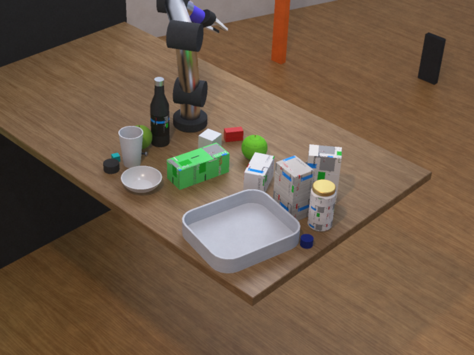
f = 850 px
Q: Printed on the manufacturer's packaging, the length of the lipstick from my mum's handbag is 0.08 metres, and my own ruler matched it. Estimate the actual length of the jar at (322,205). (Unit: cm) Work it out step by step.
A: Distance from the camera ≈ 237.4 cm
Endpoints: (319, 231), (324, 180)
Size in pixels = √((324 - 319)² + (231 - 180)²) = 51 px
Physical size = distance from the camera · size in pixels / focal length = 237.4 · 51 / 850 = 14.2 cm
